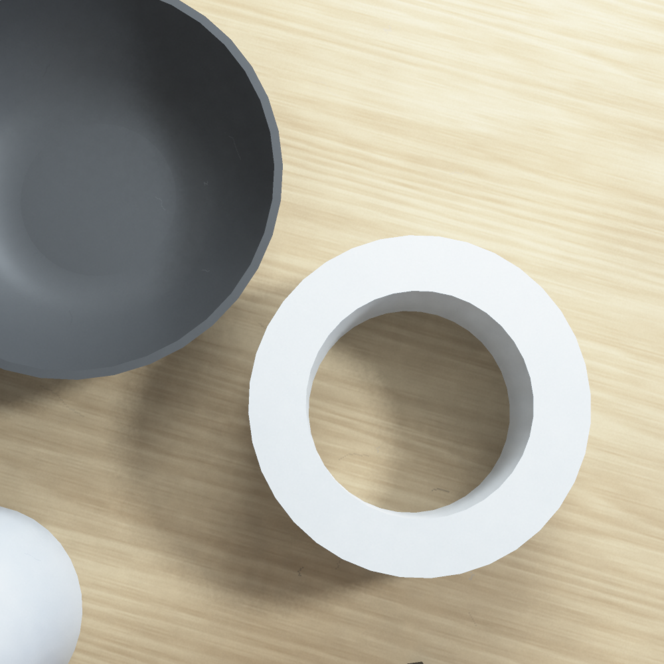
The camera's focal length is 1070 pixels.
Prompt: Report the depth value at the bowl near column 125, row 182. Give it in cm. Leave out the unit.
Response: 41.2

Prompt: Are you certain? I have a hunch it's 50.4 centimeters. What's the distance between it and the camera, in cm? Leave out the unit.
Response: 41.2

